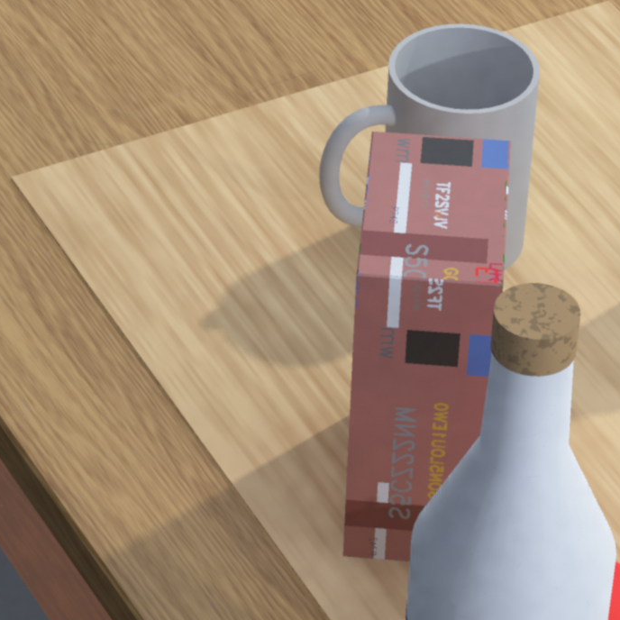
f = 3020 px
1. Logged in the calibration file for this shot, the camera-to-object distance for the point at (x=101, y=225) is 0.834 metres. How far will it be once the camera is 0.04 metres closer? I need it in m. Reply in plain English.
That comes to 0.794 metres.
